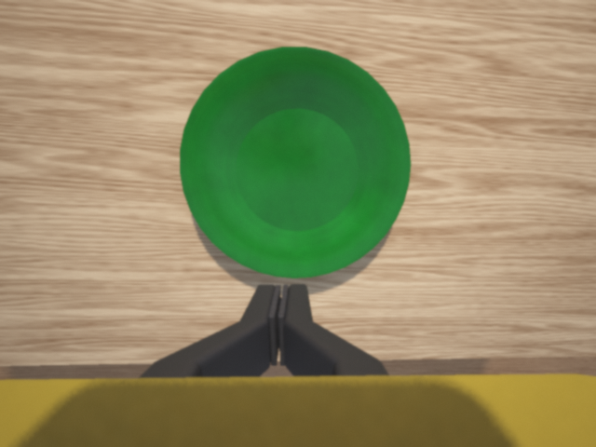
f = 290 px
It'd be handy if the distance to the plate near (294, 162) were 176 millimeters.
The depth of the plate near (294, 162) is 260 millimeters.
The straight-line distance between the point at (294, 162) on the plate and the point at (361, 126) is 66 millimeters.
